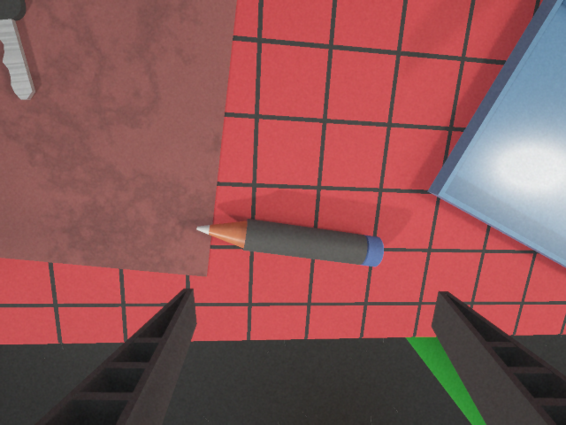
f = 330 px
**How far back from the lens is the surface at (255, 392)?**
~111.1 centimetres

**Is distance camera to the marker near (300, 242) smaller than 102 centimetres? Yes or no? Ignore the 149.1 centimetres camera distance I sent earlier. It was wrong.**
yes

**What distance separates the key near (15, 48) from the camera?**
~14.4 centimetres

